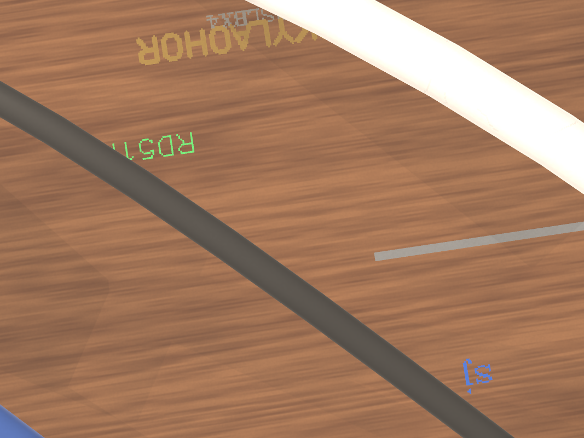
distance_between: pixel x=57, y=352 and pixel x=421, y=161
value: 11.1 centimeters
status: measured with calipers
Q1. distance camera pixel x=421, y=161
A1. Roughly 67.1 centimeters

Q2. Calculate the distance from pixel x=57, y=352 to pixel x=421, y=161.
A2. 11.1 centimeters

